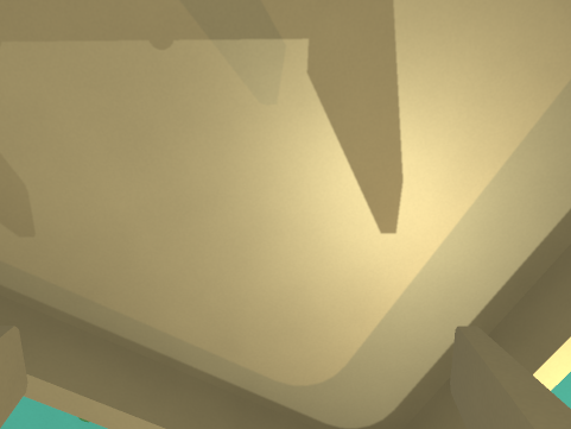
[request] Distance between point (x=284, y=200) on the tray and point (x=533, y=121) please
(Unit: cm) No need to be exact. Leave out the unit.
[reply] 6
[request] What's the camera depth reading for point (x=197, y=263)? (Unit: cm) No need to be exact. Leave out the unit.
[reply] 14
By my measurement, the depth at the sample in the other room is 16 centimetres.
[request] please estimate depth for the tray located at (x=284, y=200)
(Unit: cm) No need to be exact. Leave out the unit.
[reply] 14
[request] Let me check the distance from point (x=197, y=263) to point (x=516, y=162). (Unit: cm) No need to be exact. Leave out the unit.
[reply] 9
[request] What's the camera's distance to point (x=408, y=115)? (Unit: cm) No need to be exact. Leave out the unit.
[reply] 13
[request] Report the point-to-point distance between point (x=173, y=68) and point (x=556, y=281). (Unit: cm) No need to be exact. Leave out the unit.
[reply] 11
